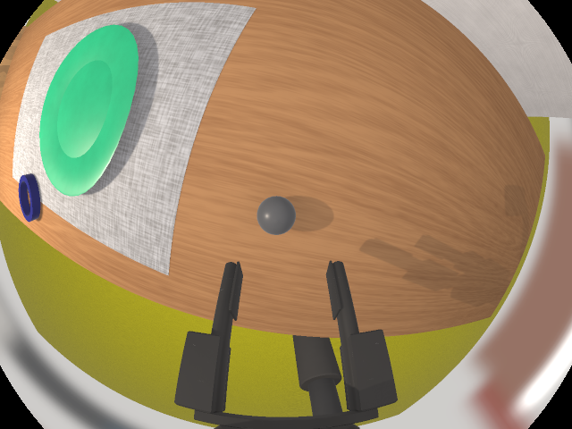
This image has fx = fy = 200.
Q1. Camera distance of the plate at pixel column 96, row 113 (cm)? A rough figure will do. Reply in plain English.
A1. The plate at pixel column 96, row 113 is at a depth of 16 cm.

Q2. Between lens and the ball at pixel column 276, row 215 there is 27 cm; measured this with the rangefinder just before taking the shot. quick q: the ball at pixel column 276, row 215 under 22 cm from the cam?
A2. No

